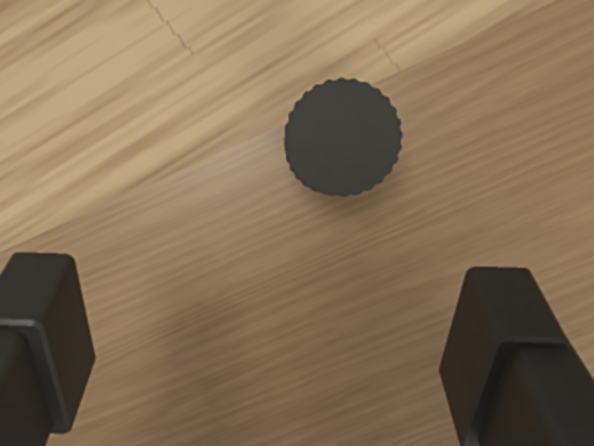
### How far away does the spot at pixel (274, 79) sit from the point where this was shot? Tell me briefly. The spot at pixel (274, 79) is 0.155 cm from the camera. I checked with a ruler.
Roughly 0.155 m. The 0.155 cm figure must have the wrong number or unit.

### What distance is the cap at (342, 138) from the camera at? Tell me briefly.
The camera is 0.124 m from the cap at (342, 138).

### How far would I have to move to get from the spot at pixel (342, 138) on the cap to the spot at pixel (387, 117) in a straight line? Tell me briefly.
Just about 0.011 m.

